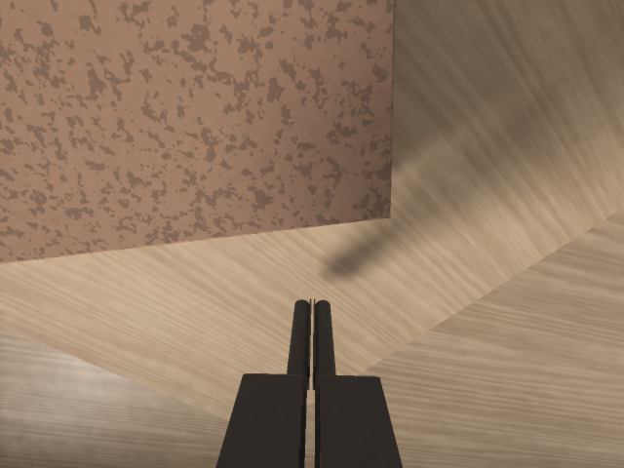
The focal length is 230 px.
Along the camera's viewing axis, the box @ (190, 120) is 5.4 centimetres out.
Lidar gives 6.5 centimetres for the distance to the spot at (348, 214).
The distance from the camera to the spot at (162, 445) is 18.1 centimetres.
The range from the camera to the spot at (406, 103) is 7.7 centimetres.
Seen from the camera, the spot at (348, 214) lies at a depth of 6.5 centimetres.
